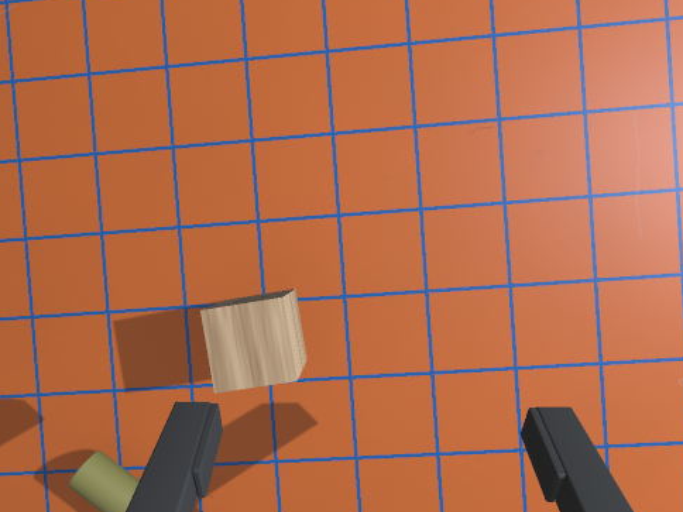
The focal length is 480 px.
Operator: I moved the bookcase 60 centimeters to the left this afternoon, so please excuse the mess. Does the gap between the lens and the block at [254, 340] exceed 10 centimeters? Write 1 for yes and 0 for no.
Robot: 1
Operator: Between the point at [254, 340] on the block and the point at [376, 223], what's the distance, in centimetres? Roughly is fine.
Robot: Looks like 6 centimeters.
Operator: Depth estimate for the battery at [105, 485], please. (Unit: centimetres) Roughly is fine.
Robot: Around 17 centimeters.
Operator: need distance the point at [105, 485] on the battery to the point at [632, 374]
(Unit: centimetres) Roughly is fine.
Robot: 19 centimeters or so.
